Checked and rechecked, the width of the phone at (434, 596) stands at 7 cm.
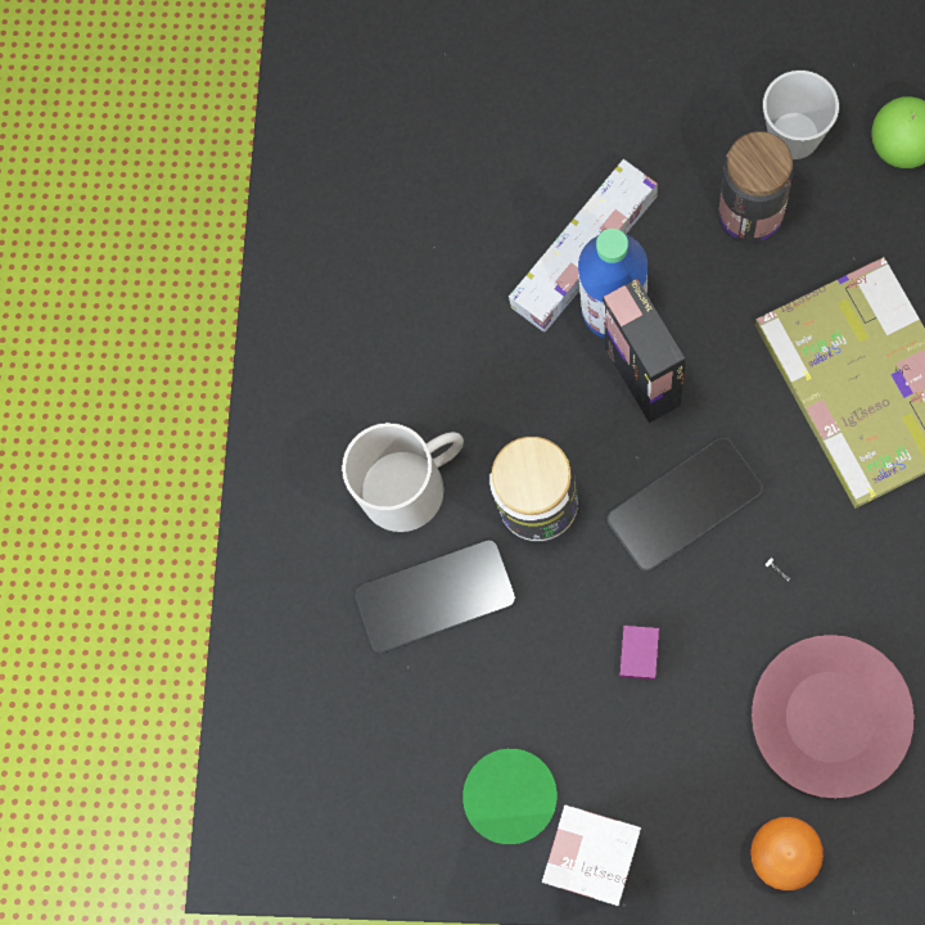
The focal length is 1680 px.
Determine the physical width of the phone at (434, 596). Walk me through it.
Real span = 7.0 cm (given)
Answer: 7.0 cm
